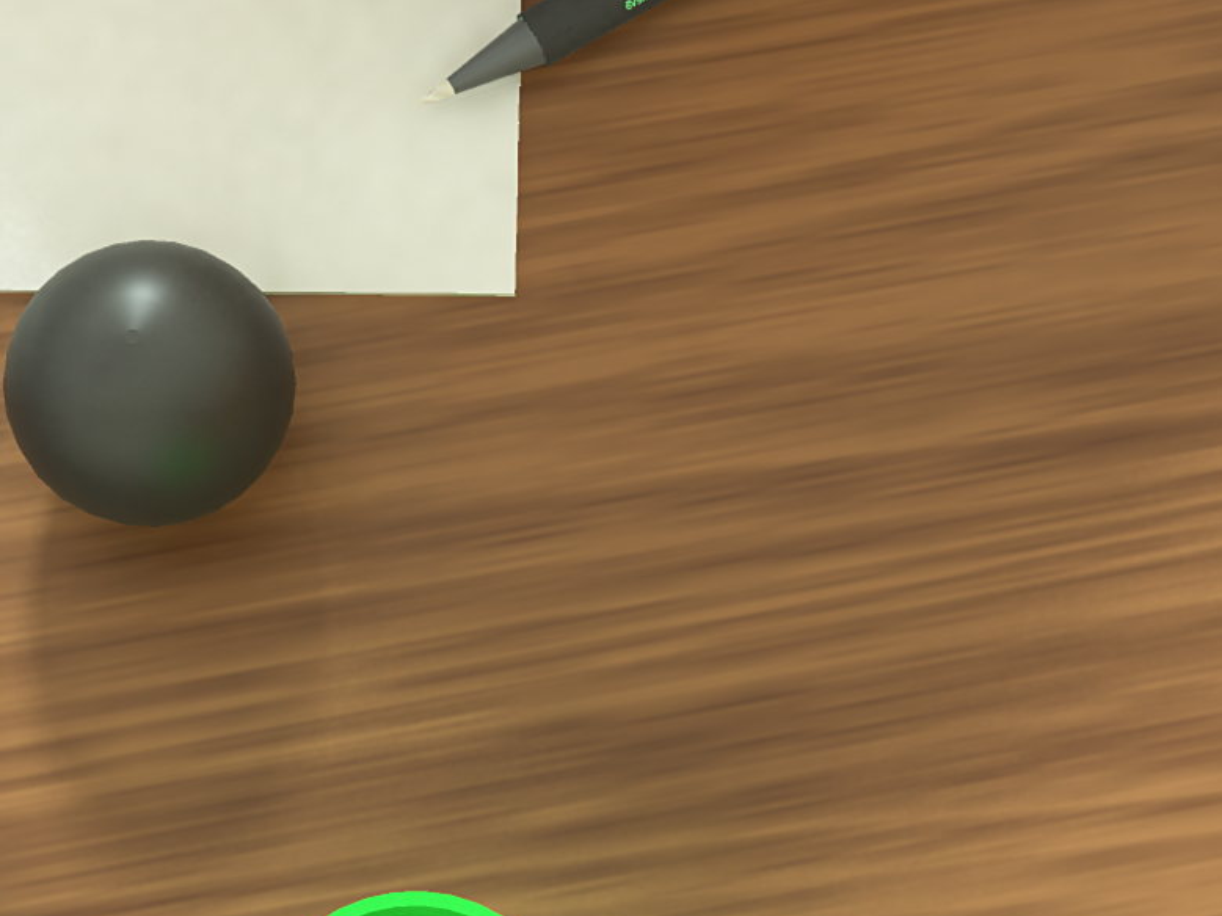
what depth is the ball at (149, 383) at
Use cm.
about 95.5 centimeters

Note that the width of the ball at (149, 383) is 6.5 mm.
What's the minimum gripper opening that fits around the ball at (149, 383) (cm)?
That 6.5 mm doesn't fit this picture. I'd estimate 6.5 centimeters.

